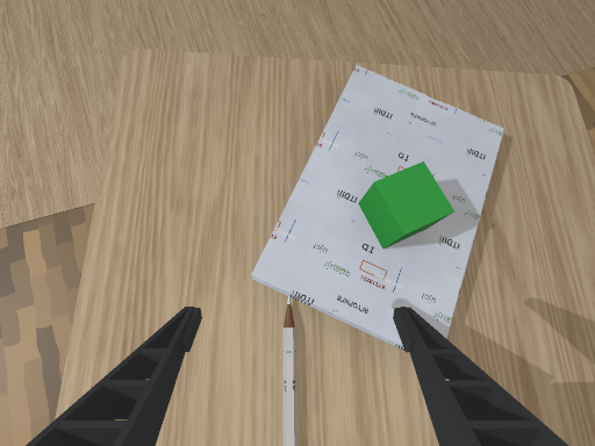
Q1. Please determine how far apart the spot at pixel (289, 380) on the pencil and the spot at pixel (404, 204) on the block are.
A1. 5.1in

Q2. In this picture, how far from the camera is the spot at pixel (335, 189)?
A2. 9.4in

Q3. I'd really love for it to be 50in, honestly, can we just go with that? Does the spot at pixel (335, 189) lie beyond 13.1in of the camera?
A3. no

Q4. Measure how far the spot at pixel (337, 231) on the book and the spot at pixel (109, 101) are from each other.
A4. 45.6in

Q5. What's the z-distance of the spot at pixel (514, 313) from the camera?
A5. 9.6in

